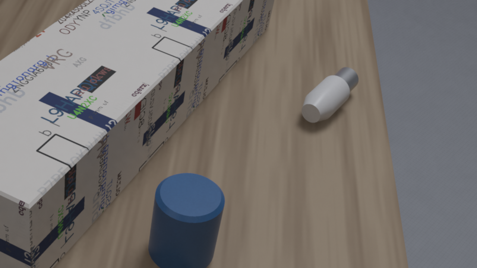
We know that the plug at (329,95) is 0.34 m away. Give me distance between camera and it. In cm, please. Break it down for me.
Depth ≈ 34.0 cm (from the question)
So the depth is 34.0 cm.
